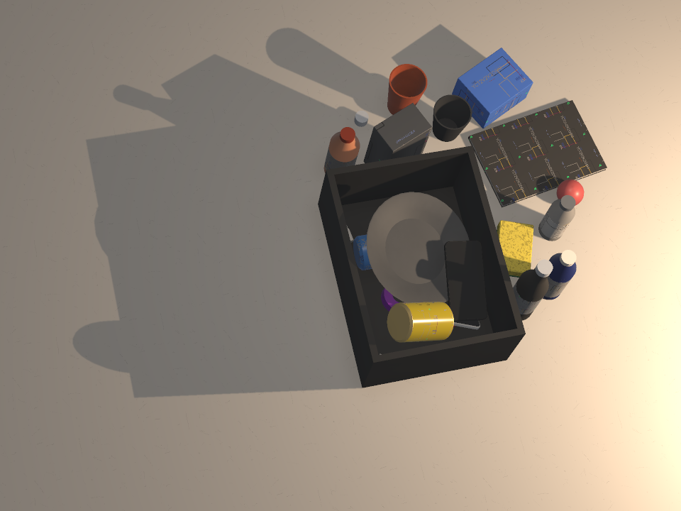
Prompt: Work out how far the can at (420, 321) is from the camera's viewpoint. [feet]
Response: 9.2 feet

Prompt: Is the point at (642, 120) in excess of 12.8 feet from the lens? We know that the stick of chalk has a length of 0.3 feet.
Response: no

